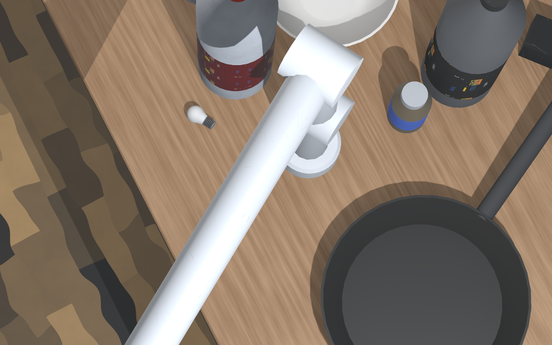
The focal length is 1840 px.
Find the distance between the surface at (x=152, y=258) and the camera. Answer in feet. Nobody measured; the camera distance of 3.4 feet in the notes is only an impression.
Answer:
9.4 feet
